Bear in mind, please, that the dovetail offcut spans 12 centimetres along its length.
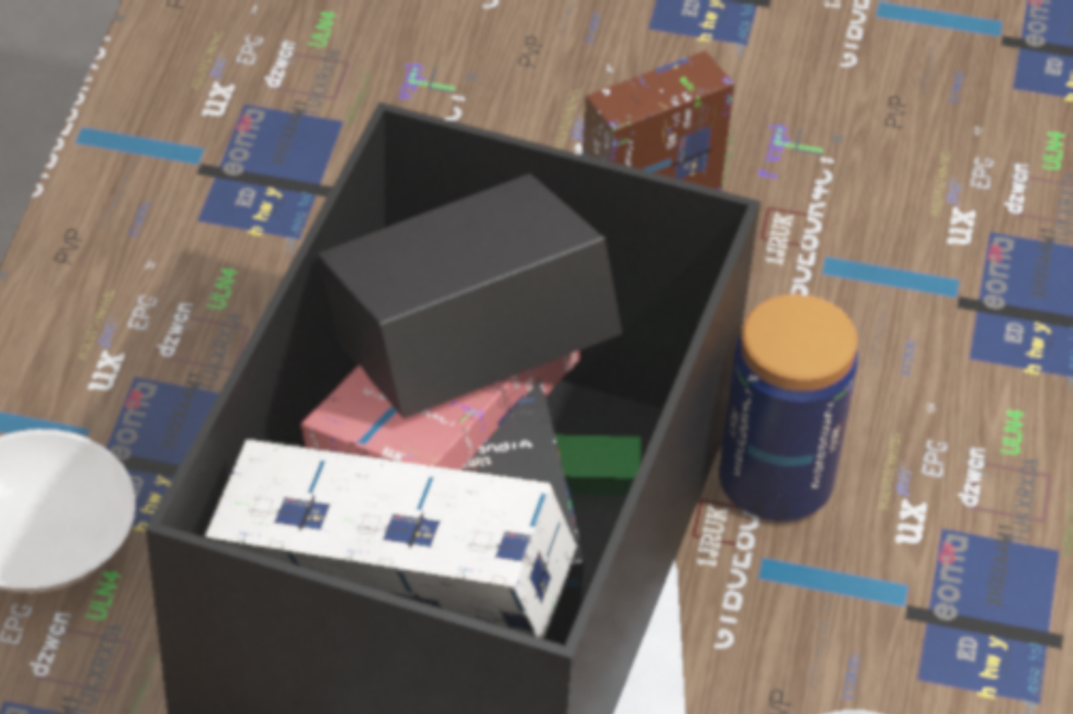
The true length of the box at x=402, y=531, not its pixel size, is 21 centimetres.
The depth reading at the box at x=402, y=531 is 164 centimetres.
